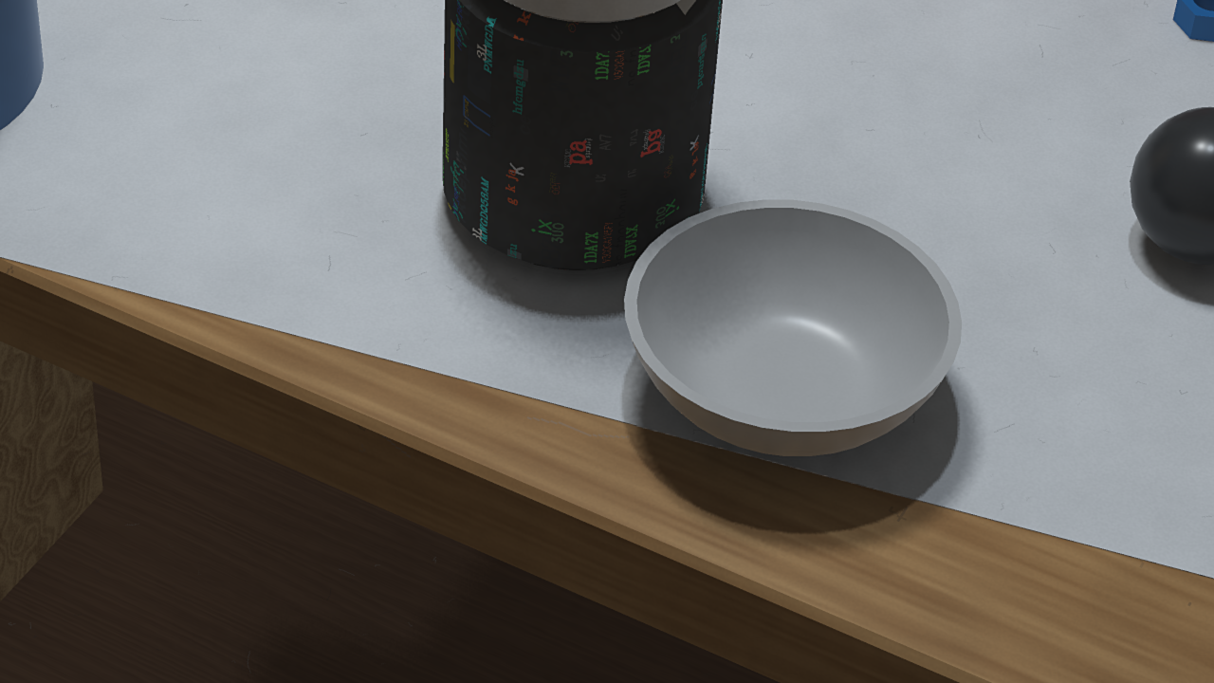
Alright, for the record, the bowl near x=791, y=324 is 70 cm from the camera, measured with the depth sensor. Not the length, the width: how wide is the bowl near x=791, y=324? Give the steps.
Depth = 70.0 cm, as given
Endpoints: (628, 327), (961, 327)
Apparent size = 961 - 628 = 333 px
Focal length ~ 2970 px
True size = depth * apparent size / focal length = 70.0 * 333 / 2970 = 7.8 cm
